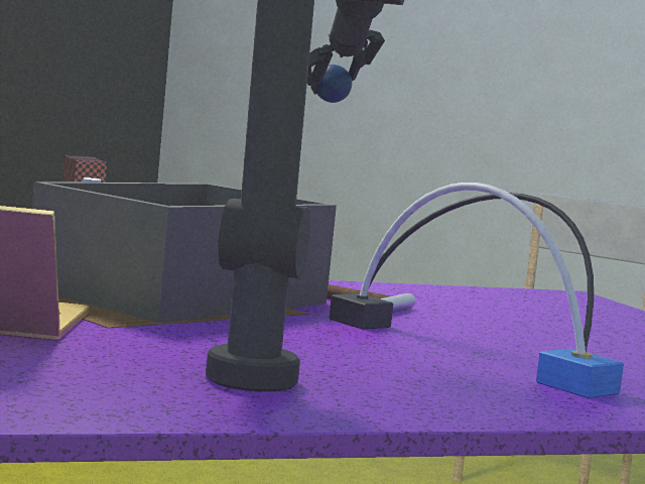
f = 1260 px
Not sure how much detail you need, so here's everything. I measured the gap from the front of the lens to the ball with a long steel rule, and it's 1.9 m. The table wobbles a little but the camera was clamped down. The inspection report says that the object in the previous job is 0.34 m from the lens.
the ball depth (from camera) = 1.9 m.
